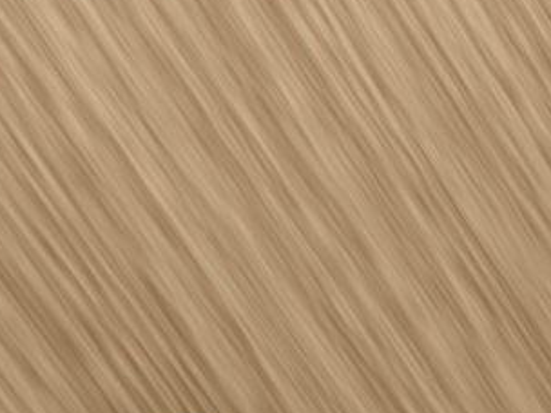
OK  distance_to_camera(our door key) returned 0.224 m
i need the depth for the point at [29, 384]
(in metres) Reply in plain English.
The camera sees the point at [29, 384] at a depth of 0.212 m.
